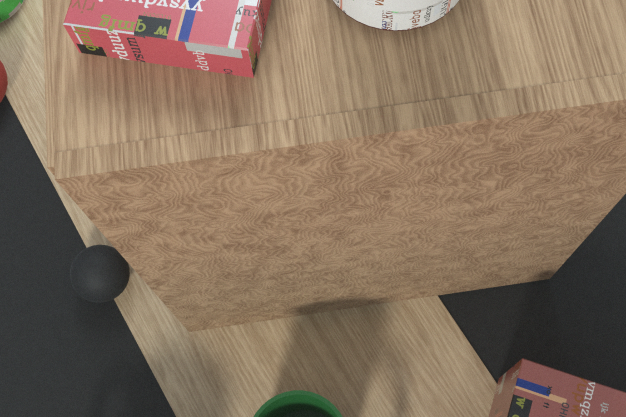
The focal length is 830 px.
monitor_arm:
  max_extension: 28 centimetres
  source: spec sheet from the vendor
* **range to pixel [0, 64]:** 77.6 centimetres
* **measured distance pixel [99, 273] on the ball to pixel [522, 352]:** 36.2 centimetres
